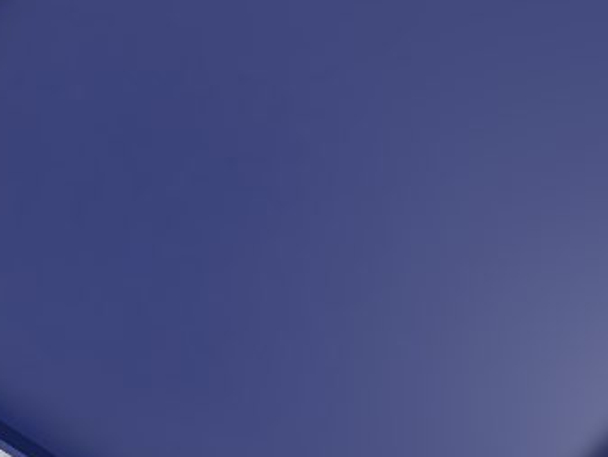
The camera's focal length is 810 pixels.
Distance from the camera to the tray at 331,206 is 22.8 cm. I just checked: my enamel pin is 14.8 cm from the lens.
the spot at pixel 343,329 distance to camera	23.7 cm.
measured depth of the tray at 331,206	22.8 cm.
